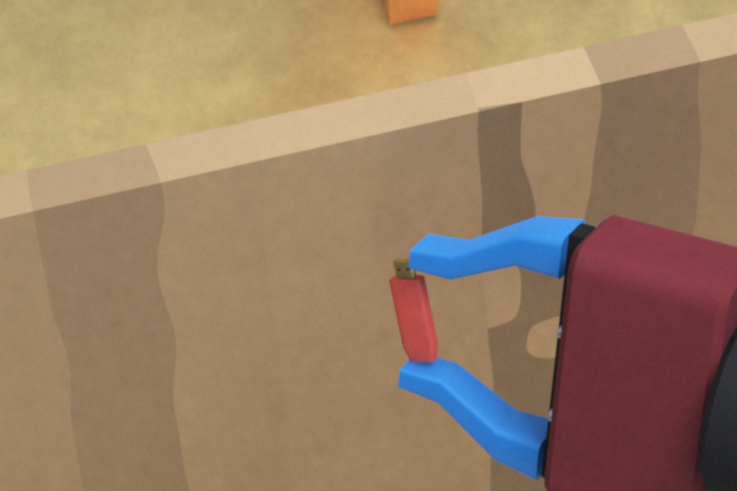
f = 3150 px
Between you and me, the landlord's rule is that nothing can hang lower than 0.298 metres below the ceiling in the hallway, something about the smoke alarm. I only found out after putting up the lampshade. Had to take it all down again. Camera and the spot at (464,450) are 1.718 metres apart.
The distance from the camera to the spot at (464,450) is 1.718 metres.
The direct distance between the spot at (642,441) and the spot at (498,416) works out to 0.086 metres.
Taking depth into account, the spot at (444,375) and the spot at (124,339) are 0.179 metres apart.
